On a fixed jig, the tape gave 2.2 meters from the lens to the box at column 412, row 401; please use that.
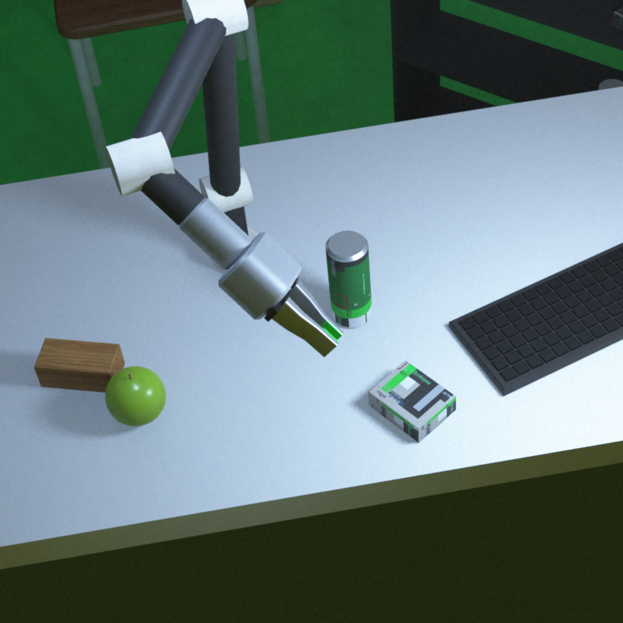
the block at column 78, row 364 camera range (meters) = 2.28
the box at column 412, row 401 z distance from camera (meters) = 2.2
